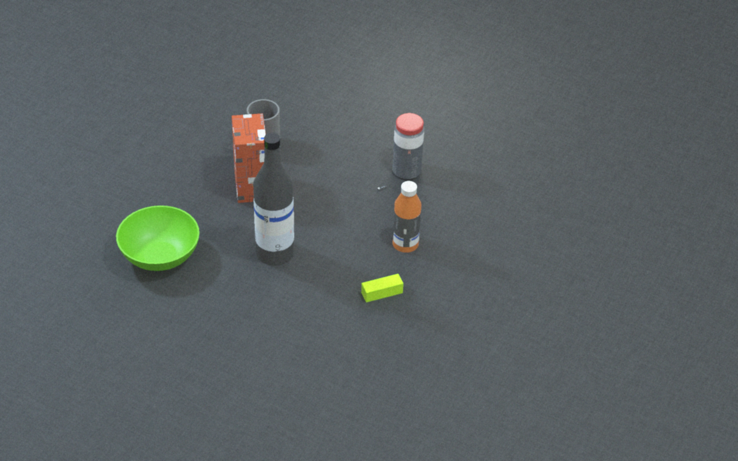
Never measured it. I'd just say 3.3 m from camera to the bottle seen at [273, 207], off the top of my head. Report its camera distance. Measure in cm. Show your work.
Real size ≈ 7.4 cm
Edge pixels: (254, 199), (293, 198)
Apparent size = √((293 - 254)² + (199 - 198)²) = 39 px
Focal length ≈ 1470 px
Depth = focal length × real size / apparent size = 1470 × 7.4 / 39 = 278.9 cm
